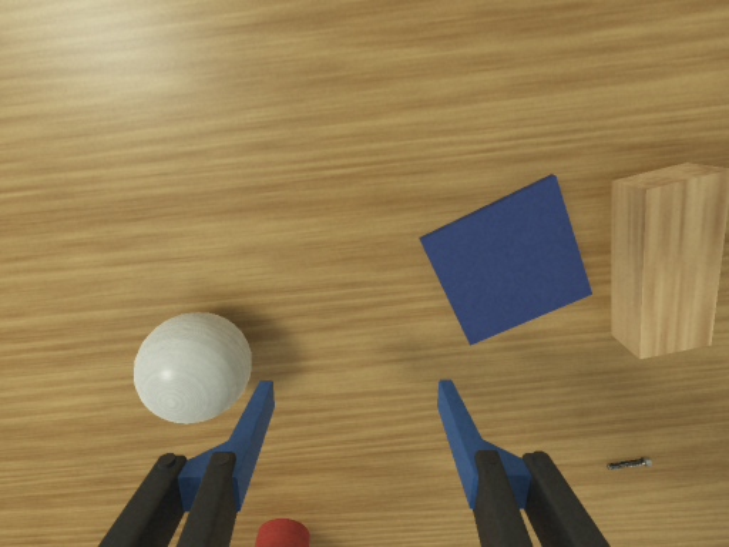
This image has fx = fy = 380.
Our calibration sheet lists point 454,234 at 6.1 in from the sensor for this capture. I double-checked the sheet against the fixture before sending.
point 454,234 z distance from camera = 6.1 in
